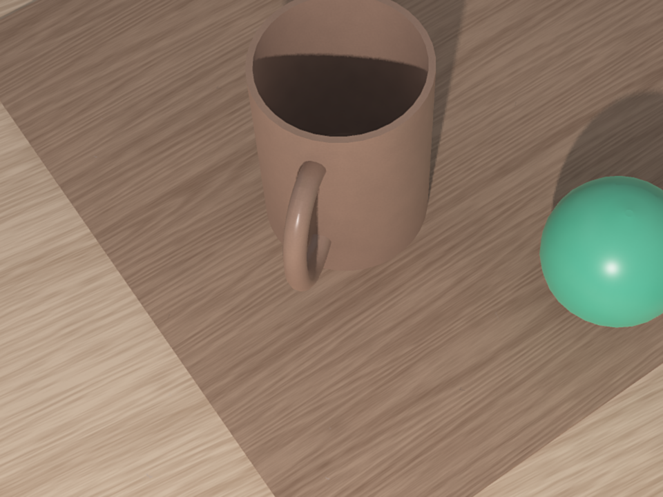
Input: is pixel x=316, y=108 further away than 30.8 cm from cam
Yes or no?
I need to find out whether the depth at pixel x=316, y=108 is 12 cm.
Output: yes
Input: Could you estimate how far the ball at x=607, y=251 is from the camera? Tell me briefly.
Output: The depth is 53.3 cm.
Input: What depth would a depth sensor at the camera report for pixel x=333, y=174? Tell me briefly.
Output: It's 52.8 cm away.
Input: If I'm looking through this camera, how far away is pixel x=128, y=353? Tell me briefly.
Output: Maybe 58.8 cm.
